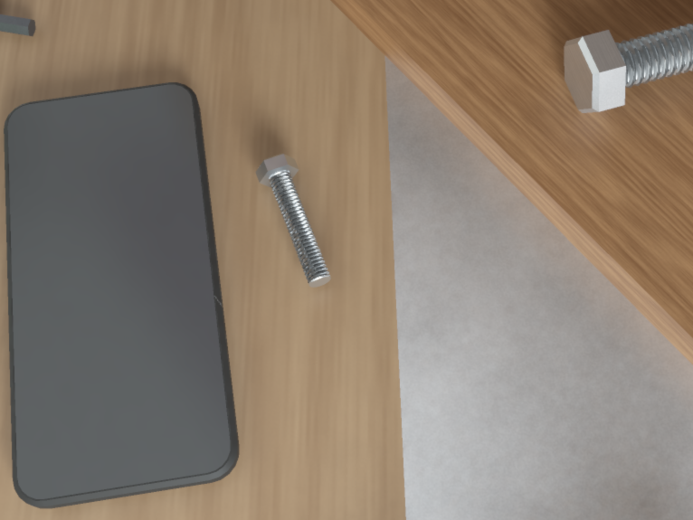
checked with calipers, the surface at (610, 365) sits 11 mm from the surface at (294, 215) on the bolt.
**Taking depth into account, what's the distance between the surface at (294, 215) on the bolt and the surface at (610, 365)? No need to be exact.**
11 mm can't be right. It looks like about 11cm.

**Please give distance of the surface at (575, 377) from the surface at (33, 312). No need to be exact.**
About 18cm

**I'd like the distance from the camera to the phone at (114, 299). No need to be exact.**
About 31cm

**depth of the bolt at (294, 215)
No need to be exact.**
About 32cm

